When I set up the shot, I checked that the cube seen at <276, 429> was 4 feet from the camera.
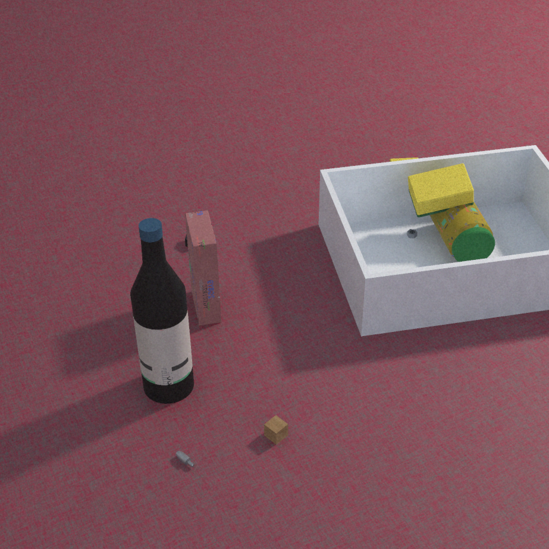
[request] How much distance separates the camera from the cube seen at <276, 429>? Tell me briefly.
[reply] 4 feet.
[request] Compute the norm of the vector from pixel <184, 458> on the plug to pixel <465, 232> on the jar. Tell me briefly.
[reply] 2 feet
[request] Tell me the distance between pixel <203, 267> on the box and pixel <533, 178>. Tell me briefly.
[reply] 2 feet
